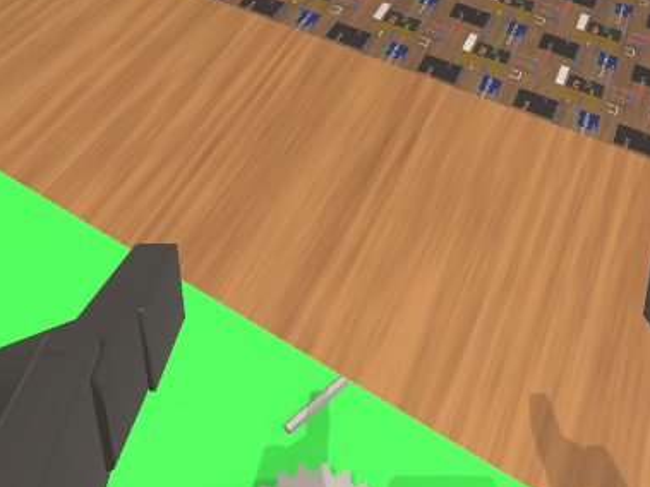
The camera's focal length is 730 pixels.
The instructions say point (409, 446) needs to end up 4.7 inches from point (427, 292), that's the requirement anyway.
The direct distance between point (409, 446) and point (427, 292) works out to 3.1 inches.
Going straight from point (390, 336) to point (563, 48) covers 69.2 inches.
